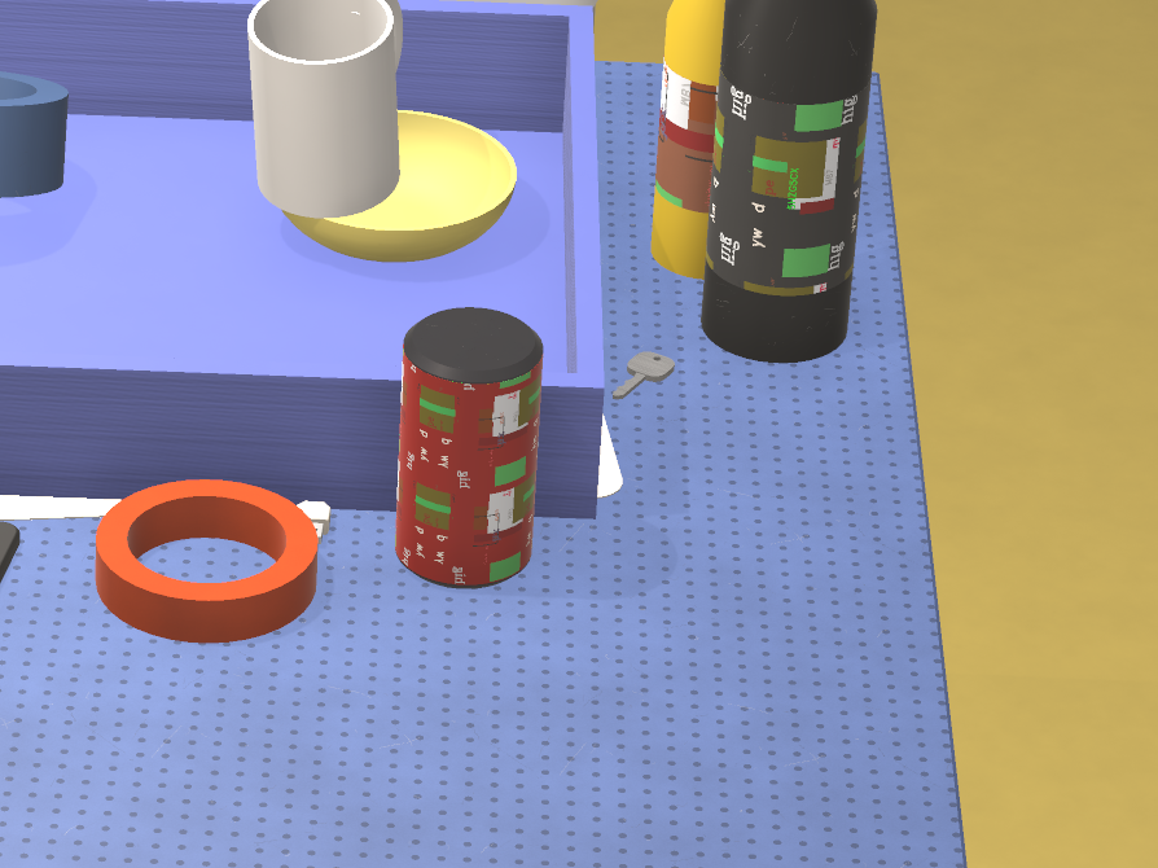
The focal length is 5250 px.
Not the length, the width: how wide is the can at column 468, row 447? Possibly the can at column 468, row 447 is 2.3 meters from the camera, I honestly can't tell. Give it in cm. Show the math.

Distance from the camera ≈ 247.6 cm
Edge pixels: (398, 445), (537, 451)
Size in the image = sqrt((537 - 398)^2 + (451 - 445)^2) = 139 px
Physical size = distance from the camera * size in the image / focal length = 247.6 * 139 / 5250 = 6.6 cm
